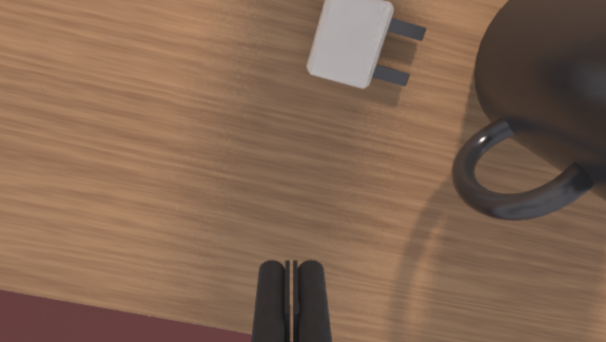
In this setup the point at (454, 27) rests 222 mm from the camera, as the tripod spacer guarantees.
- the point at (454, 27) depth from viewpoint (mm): 222
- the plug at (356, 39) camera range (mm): 208
